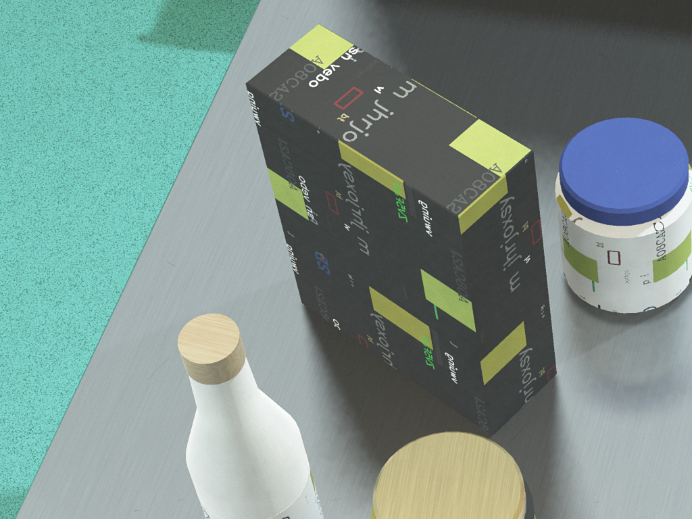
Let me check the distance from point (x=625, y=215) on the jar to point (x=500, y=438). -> Around 14.9 cm
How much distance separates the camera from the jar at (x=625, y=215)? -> Around 115.9 cm
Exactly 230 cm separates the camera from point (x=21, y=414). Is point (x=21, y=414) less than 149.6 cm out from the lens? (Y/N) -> N
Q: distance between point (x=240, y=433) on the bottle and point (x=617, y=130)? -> Around 33.1 cm
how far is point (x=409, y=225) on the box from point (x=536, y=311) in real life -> Around 11 cm
